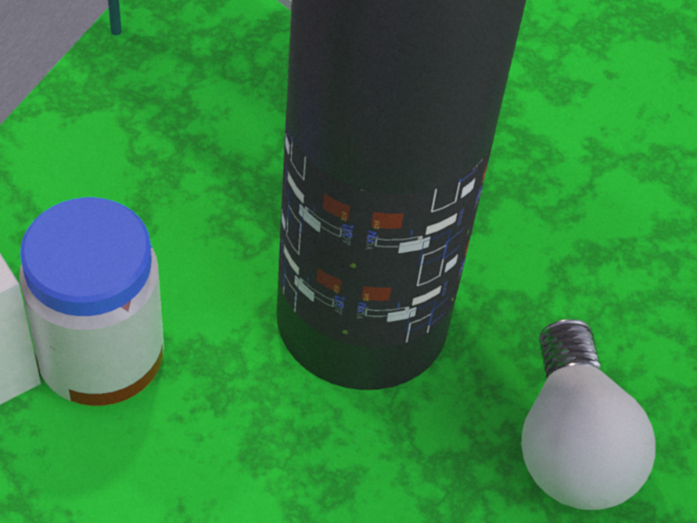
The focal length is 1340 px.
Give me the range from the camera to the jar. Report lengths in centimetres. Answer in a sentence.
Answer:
The jar is at a depth of 58.7 cm.
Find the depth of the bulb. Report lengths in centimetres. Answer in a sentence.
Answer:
The camera is separated from the bulb by 58.5 cm.
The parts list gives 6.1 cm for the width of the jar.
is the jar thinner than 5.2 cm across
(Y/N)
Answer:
N
